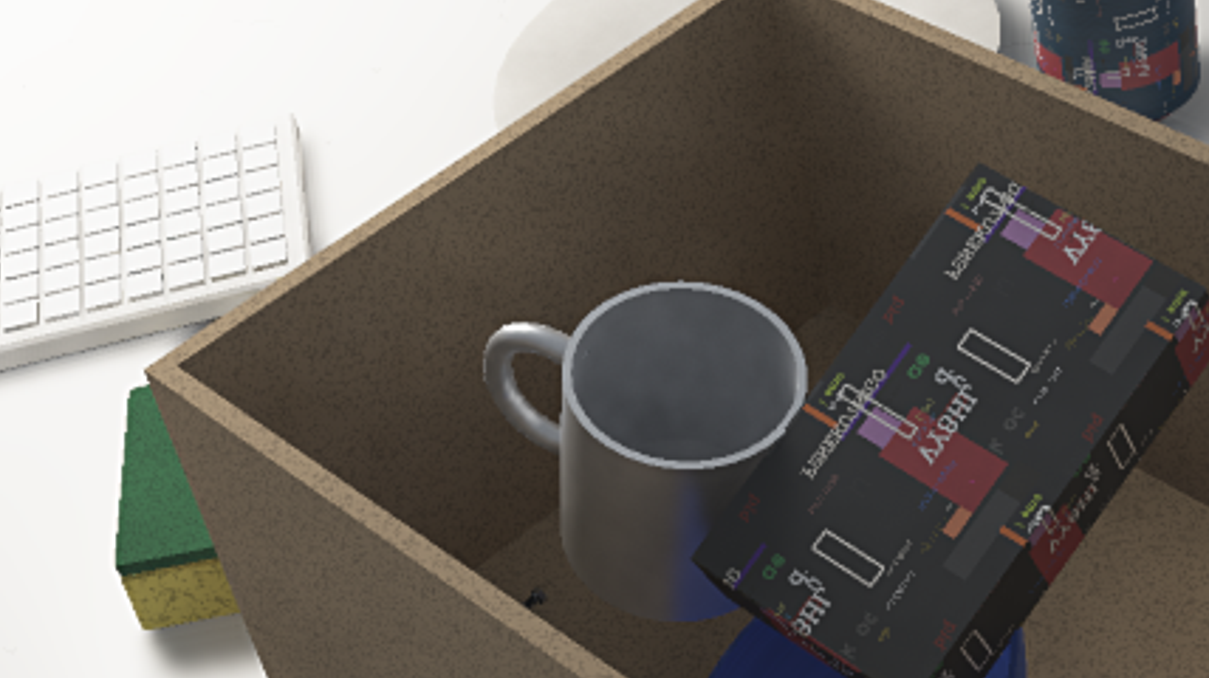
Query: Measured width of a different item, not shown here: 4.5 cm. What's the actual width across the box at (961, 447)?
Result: About 9.9 cm.
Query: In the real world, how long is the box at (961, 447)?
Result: About 16.7 cm.
